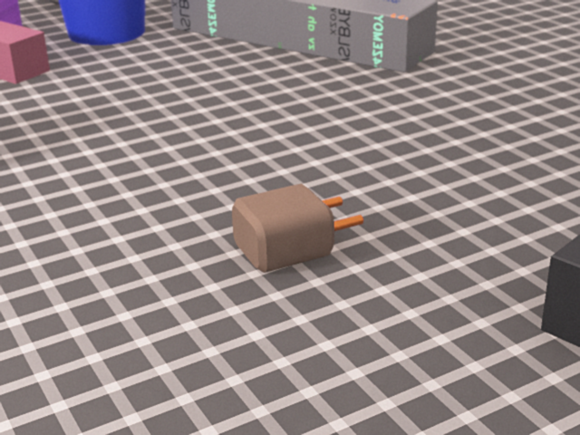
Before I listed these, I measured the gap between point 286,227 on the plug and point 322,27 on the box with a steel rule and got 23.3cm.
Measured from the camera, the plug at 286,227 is 33.1cm away.
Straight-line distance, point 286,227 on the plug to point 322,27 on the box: 23.3cm.
